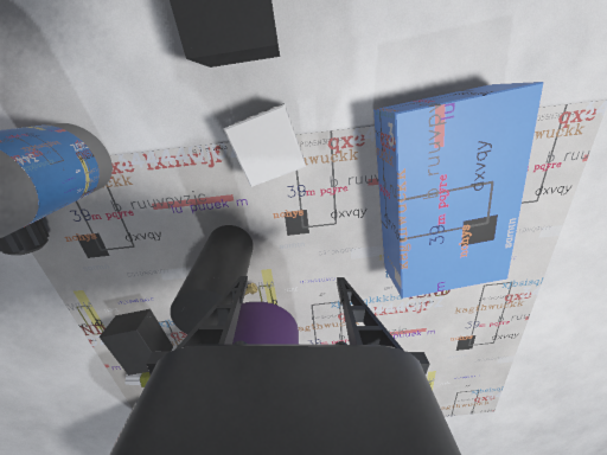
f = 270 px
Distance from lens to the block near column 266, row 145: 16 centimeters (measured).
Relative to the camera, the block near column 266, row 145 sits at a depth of 16 centimeters.
